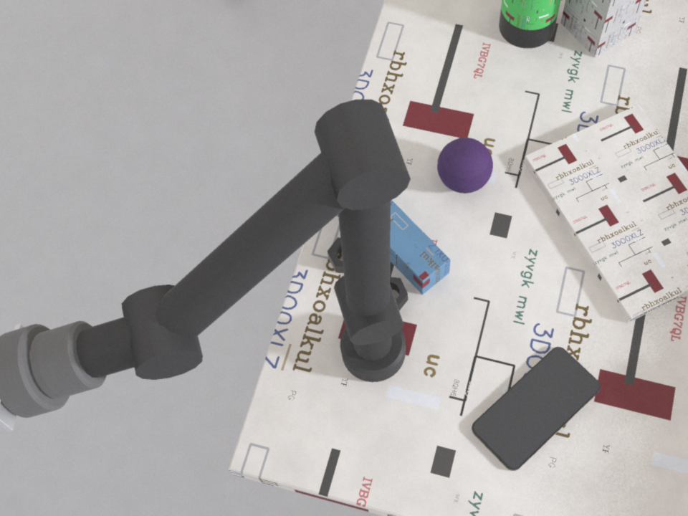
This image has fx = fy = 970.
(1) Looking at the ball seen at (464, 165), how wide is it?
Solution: roughly 6.7 cm
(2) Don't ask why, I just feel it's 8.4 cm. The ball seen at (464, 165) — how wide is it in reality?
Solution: roughly 6.7 cm
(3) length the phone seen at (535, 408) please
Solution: roughly 14.7 cm
